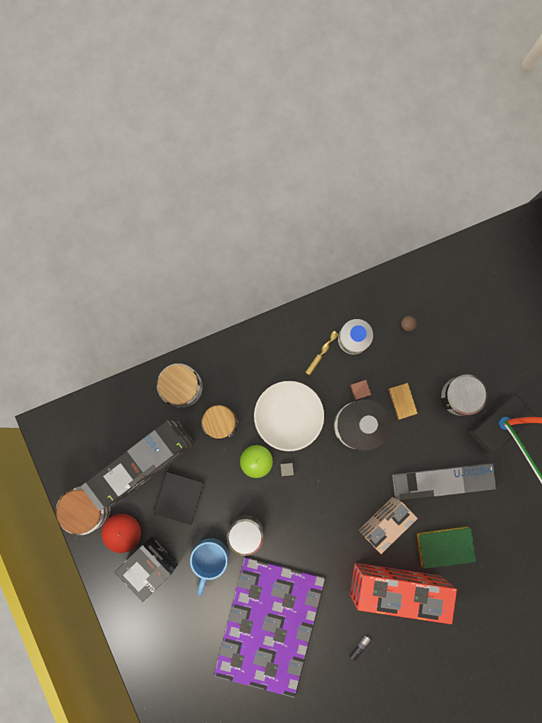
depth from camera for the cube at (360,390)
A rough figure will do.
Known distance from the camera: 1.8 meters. 1.8 meters.
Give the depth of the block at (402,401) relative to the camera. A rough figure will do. Around 1.8 meters.
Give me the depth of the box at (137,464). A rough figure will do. Around 1.6 meters.
